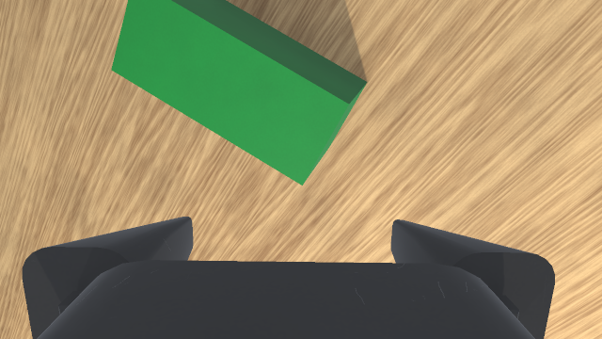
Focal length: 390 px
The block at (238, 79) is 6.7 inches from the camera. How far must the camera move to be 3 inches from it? 3.7 inches
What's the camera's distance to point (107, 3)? 9.5 inches
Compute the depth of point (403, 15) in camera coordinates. 7.8 inches
